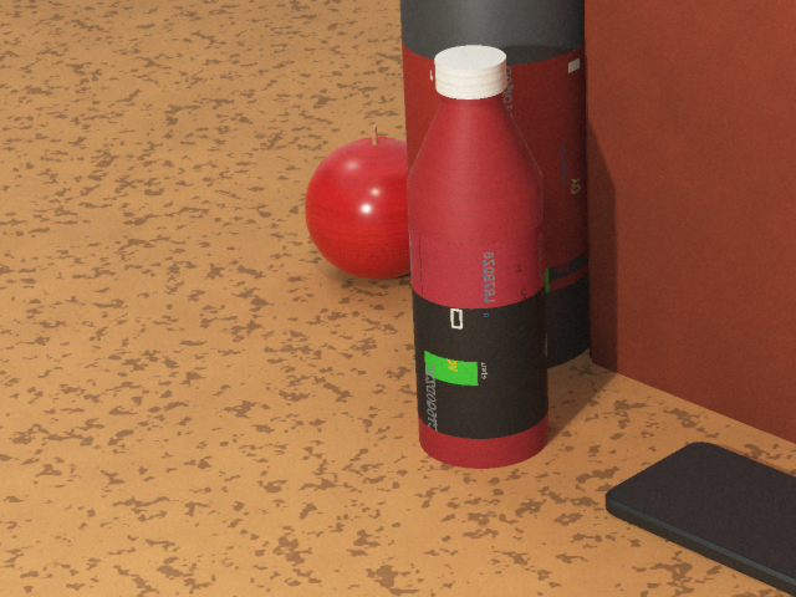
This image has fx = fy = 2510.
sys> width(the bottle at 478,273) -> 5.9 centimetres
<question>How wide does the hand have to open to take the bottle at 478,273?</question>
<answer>5.9 centimetres.</answer>
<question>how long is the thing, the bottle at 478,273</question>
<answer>19.2 centimetres.</answer>
